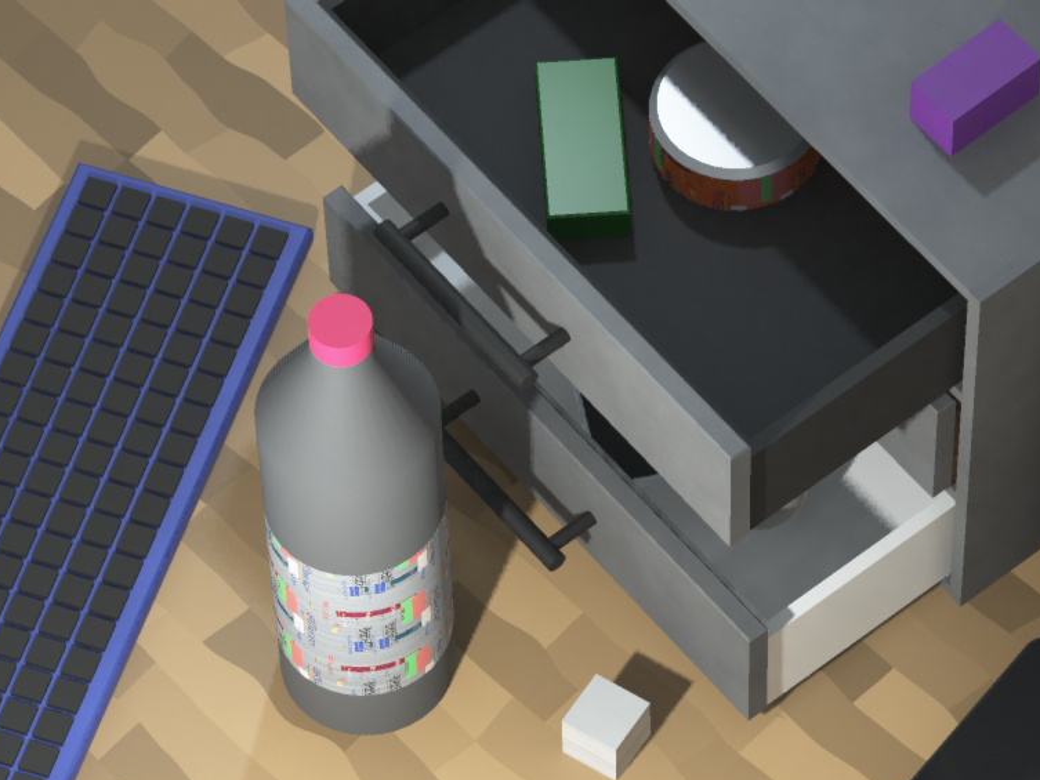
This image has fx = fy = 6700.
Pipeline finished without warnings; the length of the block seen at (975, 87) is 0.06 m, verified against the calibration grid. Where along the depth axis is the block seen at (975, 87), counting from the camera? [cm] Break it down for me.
True span: about 6.0 cm (your figure)
Opposite edges: (920, 127), (1031, 47)
Span in the image = sqrt((1031 - 920)^2 + (127 - 47)^2) = 137 px
Distance from the camera = focal length * true span / span in the image = 6700 * 6.0 / 137 = 293.4 cm
